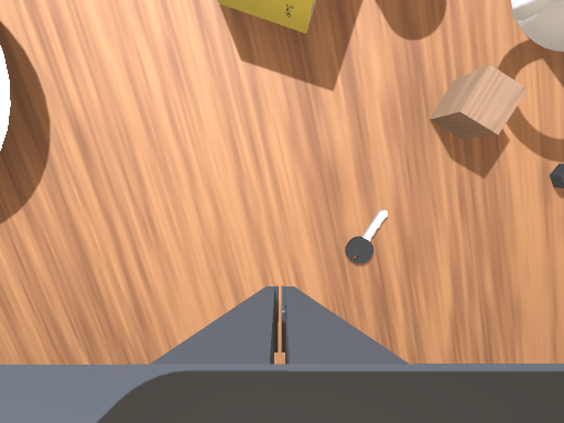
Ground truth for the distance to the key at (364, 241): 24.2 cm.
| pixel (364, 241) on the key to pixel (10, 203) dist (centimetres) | 30 |
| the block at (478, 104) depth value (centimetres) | 18.8 |
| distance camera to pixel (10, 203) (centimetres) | 23.9 |
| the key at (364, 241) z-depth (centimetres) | 24.2 |
